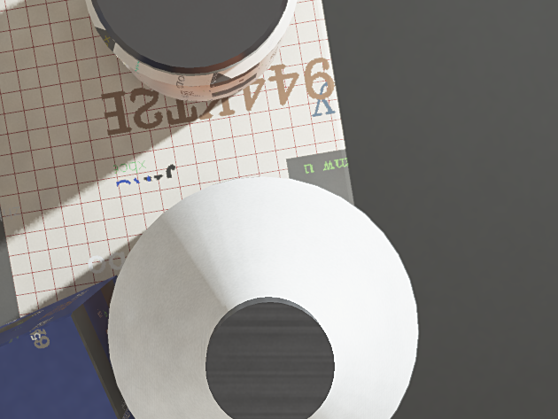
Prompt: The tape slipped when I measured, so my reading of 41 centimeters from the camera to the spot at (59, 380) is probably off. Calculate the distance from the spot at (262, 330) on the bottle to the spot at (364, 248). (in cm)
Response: 7.3 centimeters

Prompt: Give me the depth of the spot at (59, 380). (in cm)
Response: 46.8 centimeters

